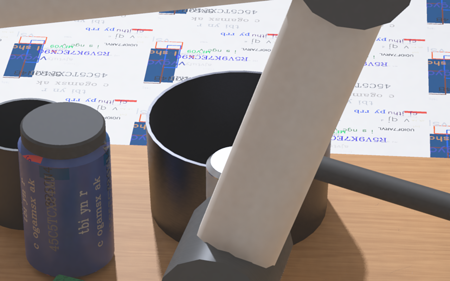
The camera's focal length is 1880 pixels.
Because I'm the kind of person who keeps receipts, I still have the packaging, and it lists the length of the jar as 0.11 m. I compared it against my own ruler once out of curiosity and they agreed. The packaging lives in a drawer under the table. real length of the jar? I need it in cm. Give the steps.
Actual span ≈ 11.0 cm (from the question)
No estimate is needed, so the answer is 11.0 cm.
